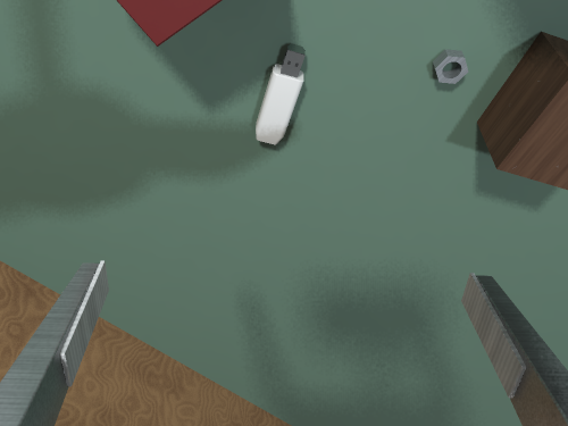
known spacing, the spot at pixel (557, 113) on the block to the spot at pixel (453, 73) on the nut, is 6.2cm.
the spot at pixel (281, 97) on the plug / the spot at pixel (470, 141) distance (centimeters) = 13.3
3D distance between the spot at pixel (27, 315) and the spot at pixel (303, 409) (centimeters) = 34.4
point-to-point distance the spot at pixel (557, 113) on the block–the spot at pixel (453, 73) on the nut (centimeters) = 6.2
